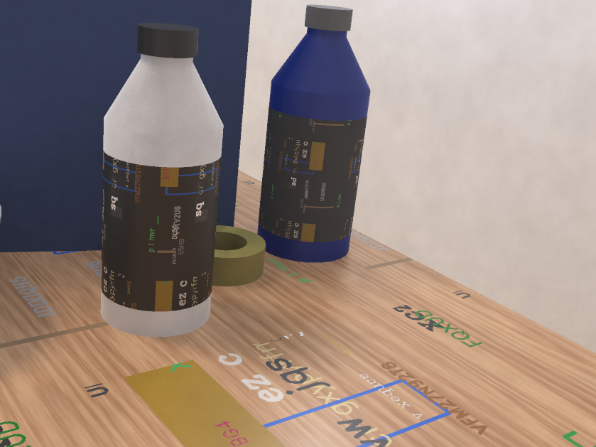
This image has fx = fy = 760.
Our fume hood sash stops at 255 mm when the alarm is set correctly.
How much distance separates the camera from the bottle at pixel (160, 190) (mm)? approx. 370 mm
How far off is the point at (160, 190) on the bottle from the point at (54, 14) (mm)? approx. 146 mm
